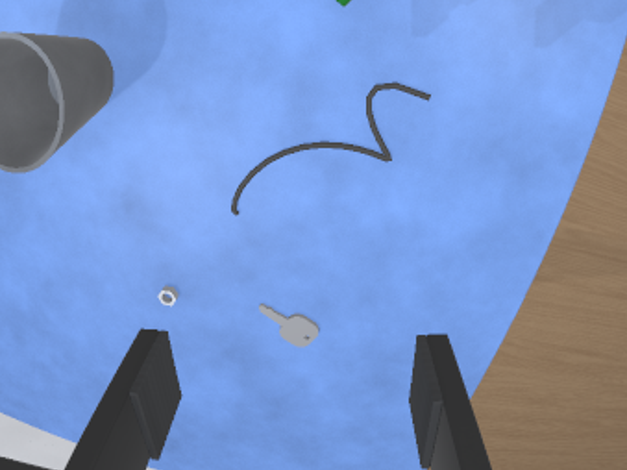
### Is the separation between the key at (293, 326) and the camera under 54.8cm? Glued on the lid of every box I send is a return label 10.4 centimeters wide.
Yes

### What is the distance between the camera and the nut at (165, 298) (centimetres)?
35.3

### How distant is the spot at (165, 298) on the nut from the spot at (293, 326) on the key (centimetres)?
9.8

